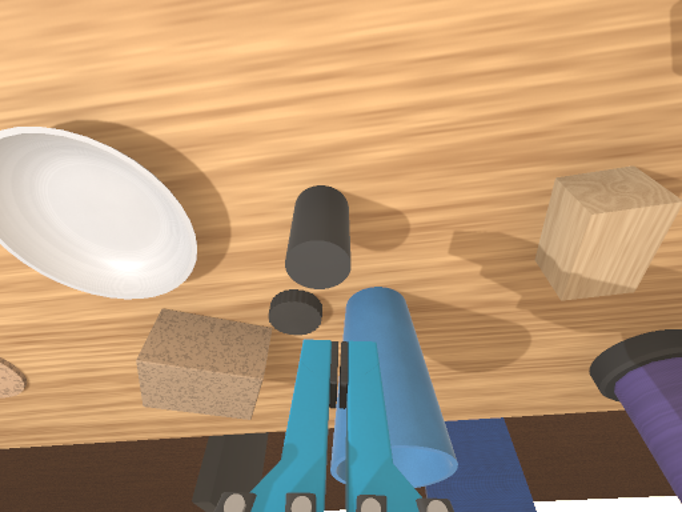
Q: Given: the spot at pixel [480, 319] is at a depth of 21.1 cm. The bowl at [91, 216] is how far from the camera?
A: About 15.6 cm
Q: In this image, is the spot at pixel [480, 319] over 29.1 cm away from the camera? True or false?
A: False
